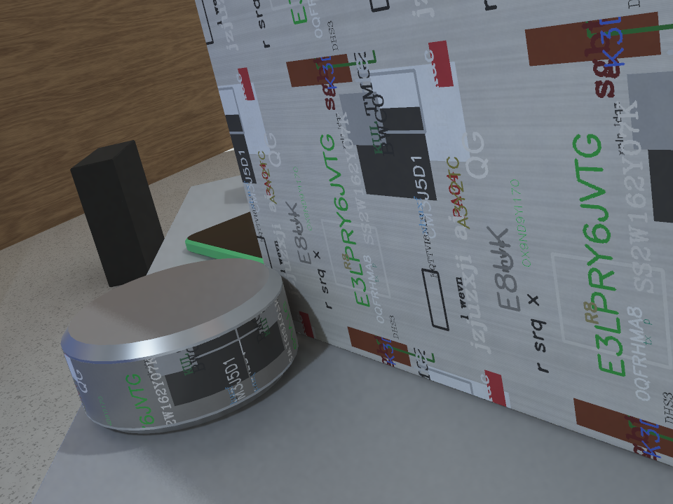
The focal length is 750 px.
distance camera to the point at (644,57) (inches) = 6.1
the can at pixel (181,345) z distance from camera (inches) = 9.7
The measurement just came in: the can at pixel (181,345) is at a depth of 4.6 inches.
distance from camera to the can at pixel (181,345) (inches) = 4.6
